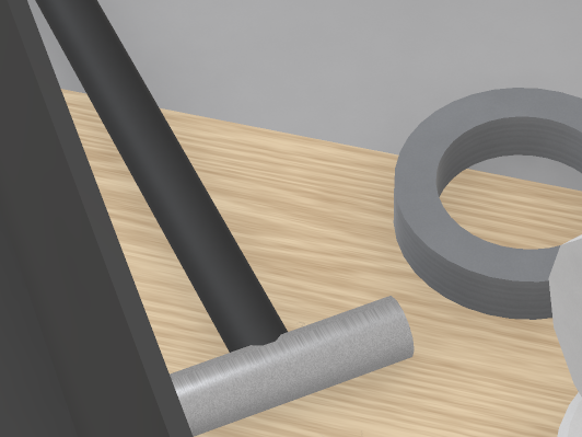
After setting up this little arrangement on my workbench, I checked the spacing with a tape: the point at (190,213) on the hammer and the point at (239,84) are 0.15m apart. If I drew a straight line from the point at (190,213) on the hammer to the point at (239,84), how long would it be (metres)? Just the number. 0.15
